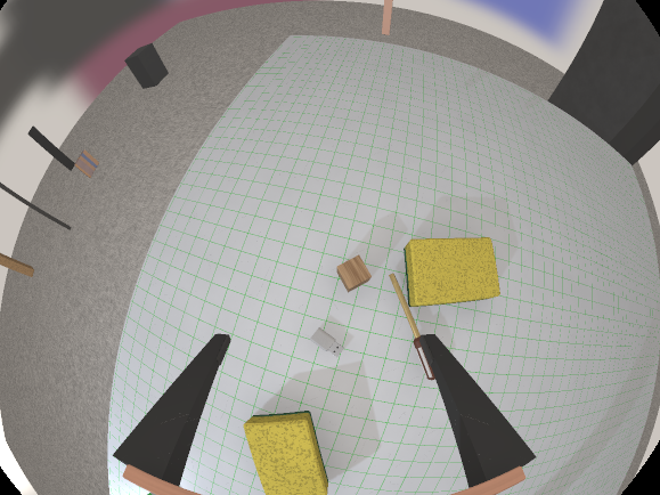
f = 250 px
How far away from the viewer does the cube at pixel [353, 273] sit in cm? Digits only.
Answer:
23.3
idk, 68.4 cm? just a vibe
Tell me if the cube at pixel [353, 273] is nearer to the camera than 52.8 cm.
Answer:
yep
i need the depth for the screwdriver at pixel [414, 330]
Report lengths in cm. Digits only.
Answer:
22.8
